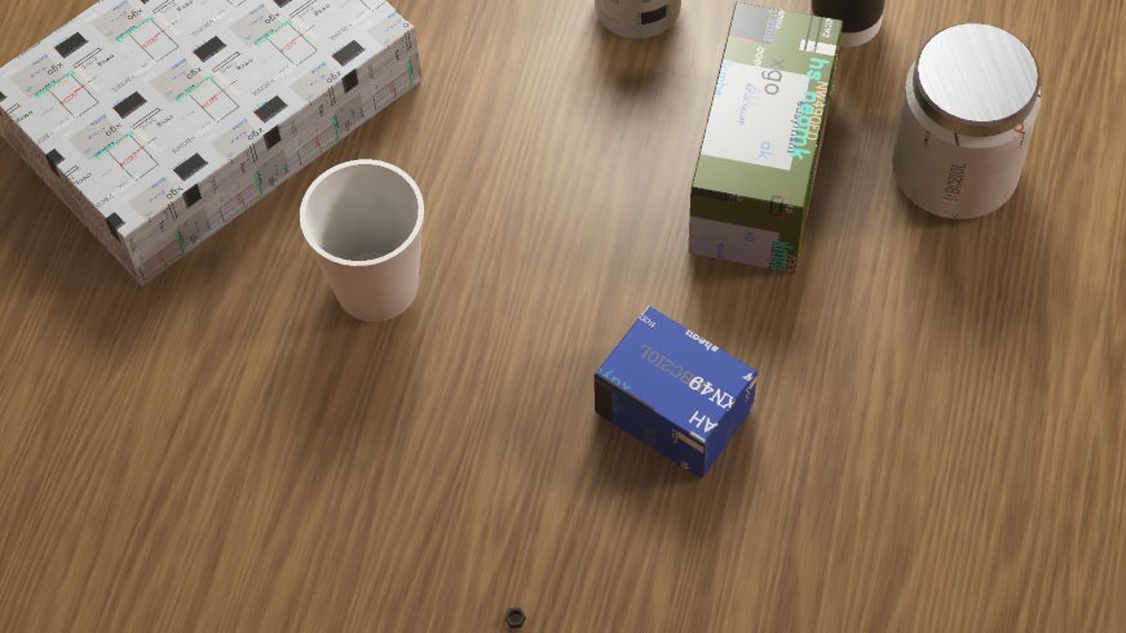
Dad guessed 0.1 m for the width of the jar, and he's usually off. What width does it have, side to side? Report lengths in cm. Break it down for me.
Distance: about 126.6 cm
Edge pixels: (902, 102), (1029, 138)
Apparent size = sqrt((1029 - 902)^2 + (138 - 102)^2) = 132 px
Focal length: about 2220 px
Actual size = distance * apparent size / focal length = 126.6 * 132 / 2220 = 7.5 cm
